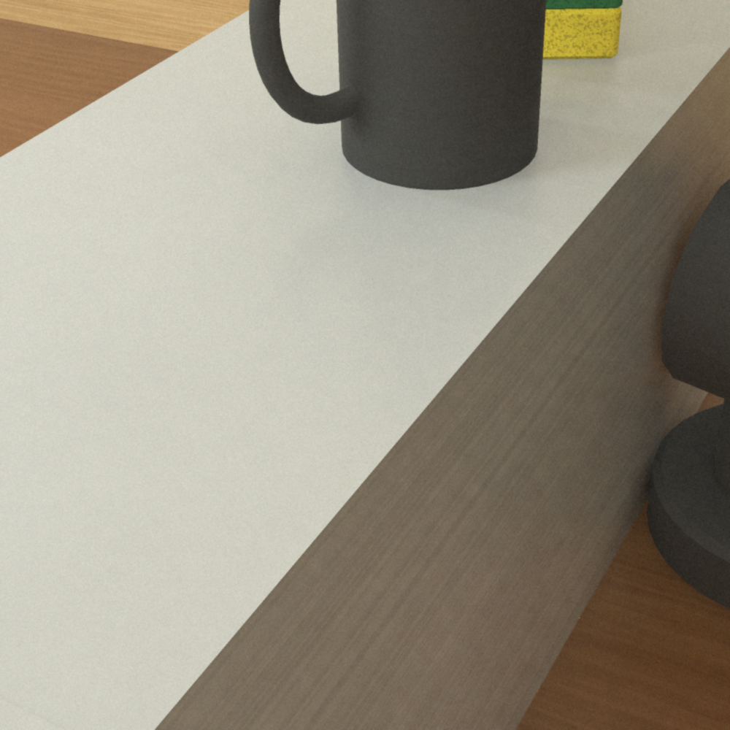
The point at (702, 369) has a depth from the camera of 56.6 cm.
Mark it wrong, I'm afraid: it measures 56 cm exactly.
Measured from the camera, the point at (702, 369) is 56 cm away.
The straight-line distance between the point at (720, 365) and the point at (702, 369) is 1.1 cm.
